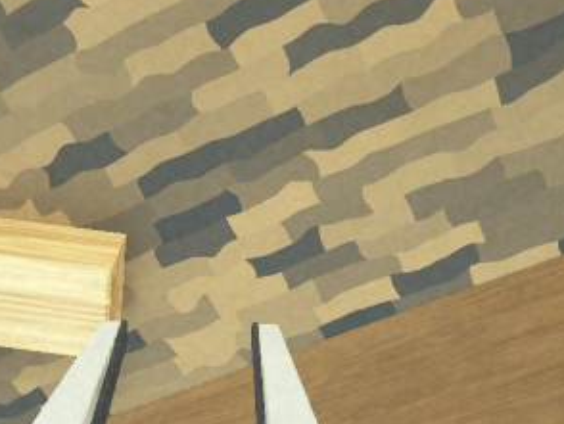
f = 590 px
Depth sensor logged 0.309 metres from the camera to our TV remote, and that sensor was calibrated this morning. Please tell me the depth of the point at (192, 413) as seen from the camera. 1.298 metres
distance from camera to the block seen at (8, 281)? 0.198 metres
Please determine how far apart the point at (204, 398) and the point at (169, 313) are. 1.108 metres
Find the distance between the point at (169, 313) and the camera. 0.24 metres
